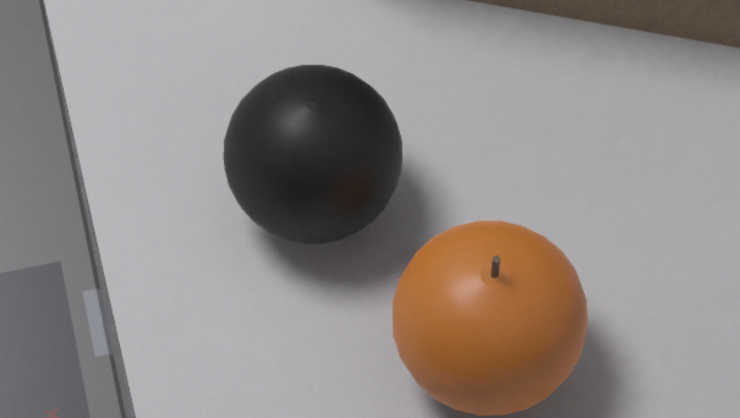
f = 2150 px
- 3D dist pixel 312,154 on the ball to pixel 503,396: 10 cm
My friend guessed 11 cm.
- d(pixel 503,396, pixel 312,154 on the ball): 10 cm
